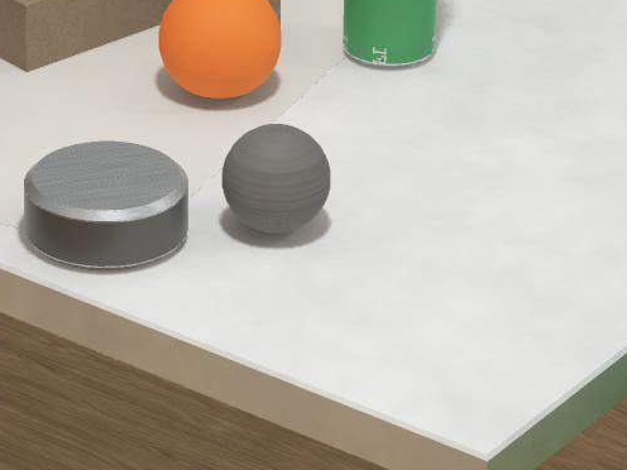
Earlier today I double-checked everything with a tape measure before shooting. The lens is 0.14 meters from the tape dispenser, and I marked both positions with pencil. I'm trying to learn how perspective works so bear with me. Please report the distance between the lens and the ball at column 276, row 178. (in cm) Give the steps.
Actual span ≈ 5.5 cm
Edge pixels: (227, 203), (323, 155)
Apparent span = √((323 − 227)² + (203 − 155)²) = 107 px
Focal length ≈ 3490 px
Distance from the camera = focal length × actual span ÷ apparent span = 3490 × 5.5 ÷ 107 = 179.4 cm
